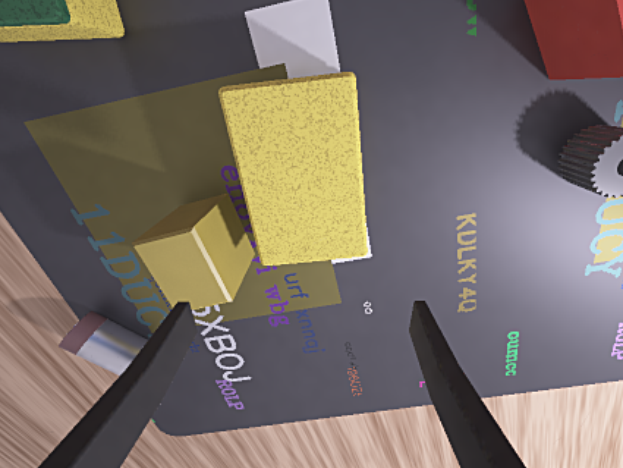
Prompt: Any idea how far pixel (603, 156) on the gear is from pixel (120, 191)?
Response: 10.2 in

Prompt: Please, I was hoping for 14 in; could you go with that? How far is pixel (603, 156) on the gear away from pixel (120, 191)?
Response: 10.2 in

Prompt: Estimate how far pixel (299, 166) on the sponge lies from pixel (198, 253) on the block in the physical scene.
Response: 2.4 in

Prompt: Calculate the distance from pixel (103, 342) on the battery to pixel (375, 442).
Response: 9.8 in

